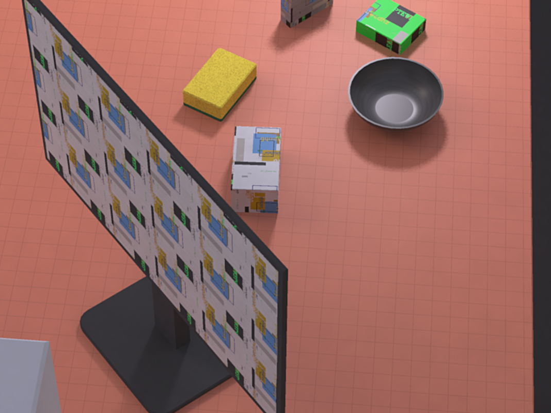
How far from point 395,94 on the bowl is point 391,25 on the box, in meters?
0.14 meters
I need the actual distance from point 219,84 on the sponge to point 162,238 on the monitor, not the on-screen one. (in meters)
0.57 meters
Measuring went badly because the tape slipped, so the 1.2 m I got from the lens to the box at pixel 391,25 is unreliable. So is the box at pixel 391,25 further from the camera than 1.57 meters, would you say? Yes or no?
yes
